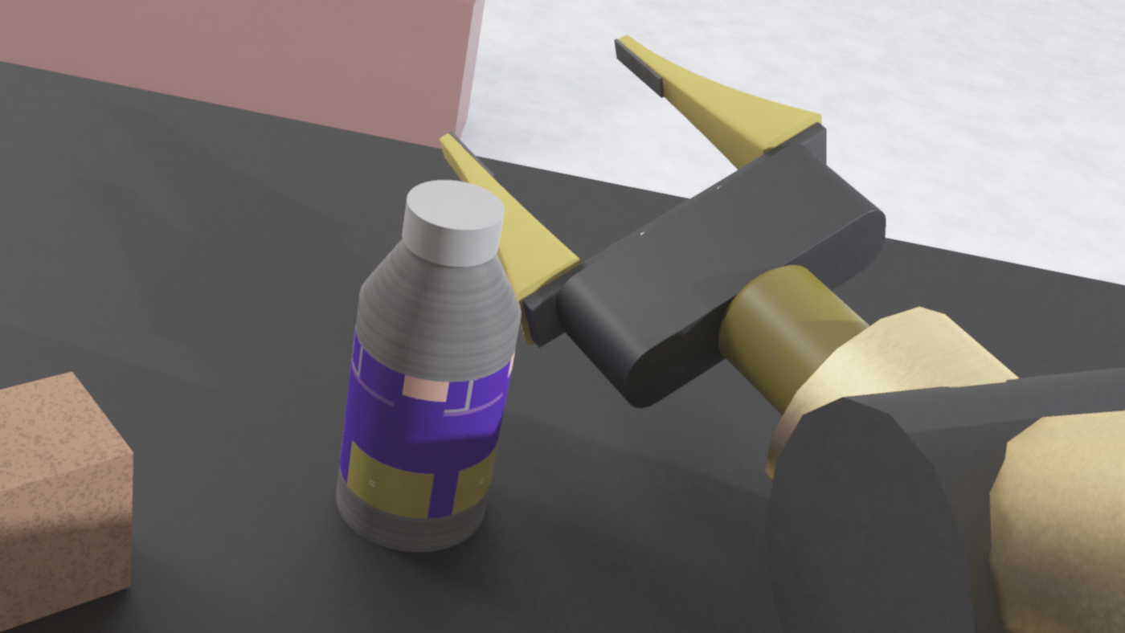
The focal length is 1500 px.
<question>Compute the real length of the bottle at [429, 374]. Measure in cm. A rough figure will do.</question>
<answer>roughly 13 cm</answer>
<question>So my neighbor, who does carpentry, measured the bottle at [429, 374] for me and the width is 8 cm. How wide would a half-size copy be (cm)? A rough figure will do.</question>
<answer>4 cm</answer>
